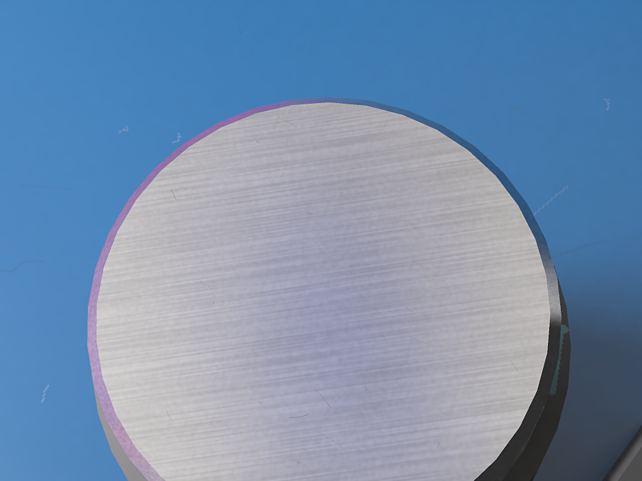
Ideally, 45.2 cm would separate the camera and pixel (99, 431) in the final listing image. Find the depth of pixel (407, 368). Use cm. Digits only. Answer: 21.6
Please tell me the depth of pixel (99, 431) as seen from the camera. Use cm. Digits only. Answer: 34.3
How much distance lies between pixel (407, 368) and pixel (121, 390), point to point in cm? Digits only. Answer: 4.7
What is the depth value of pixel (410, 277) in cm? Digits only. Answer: 22.1
